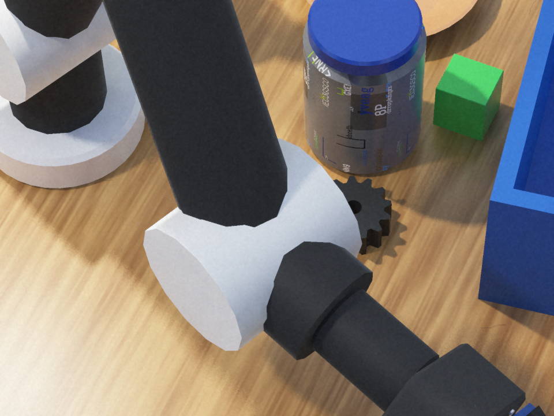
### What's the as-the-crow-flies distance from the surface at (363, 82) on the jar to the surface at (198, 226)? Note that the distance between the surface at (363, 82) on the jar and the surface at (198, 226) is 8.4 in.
8.4 in

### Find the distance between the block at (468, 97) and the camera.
57.5 in

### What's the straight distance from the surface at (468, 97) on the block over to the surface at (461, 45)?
3.8 in

